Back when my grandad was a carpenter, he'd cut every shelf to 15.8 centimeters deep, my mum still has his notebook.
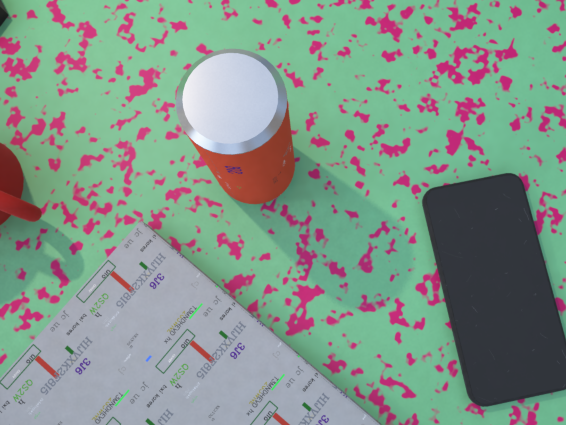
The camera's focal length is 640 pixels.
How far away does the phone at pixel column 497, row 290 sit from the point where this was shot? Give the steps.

Real size ≈ 6.8 cm
Edge pixels: (445, 301), (548, 276)
Size in pixels = √((548 - 445)² + (301 - 276)²) = 106 px
Depth = focal length × real size / size in pixels = 640 × 6.8 / 106 = 41.1 cm
